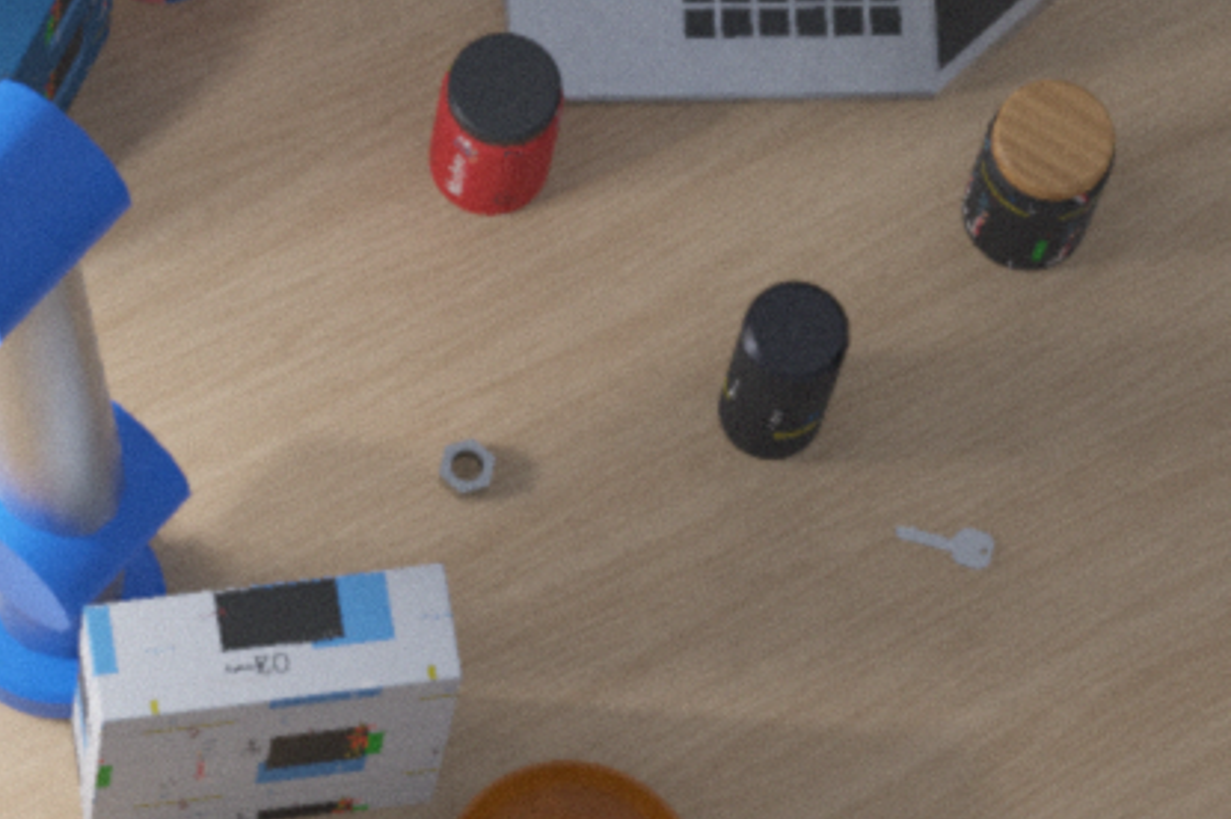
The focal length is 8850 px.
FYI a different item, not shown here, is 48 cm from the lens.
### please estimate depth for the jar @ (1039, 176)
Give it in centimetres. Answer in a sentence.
Along the camera's viewing axis, the jar @ (1039, 176) is 438 centimetres out.

